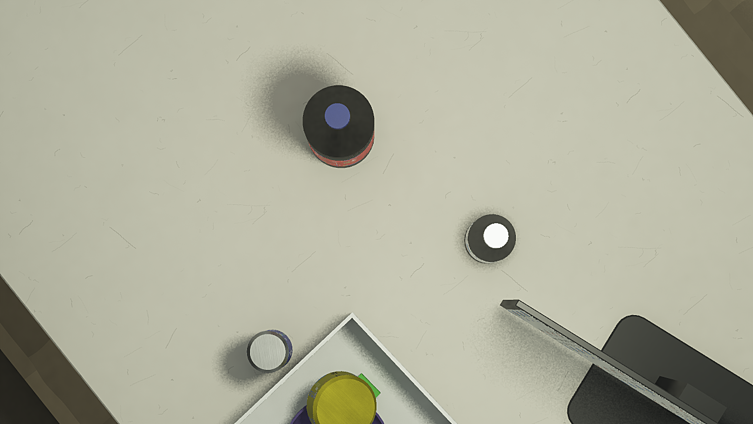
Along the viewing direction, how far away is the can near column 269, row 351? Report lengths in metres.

2.87 metres

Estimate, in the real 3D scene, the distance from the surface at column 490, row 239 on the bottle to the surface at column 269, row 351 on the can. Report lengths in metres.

0.32 metres

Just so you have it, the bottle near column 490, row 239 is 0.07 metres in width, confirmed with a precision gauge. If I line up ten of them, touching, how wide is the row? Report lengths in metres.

0.7 metres

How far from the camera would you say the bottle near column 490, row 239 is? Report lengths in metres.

2.91 metres

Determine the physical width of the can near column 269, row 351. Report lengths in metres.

0.06 metres

